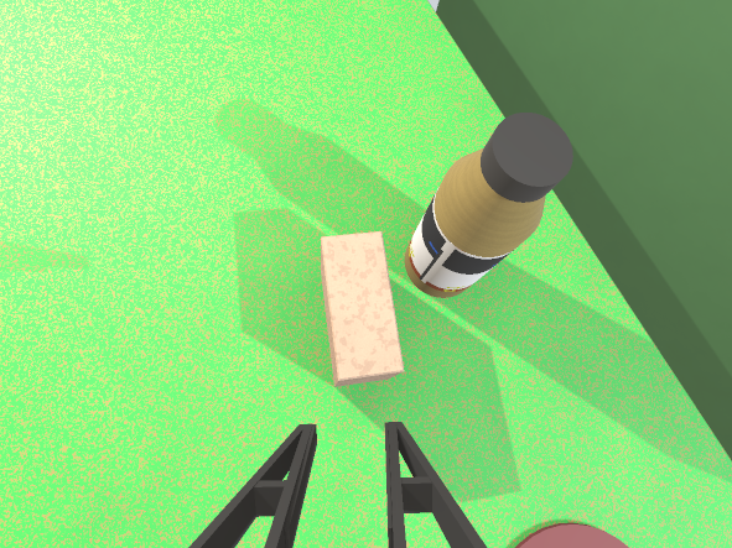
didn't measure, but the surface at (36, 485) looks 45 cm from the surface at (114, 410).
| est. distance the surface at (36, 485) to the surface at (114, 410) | 4.8 cm |
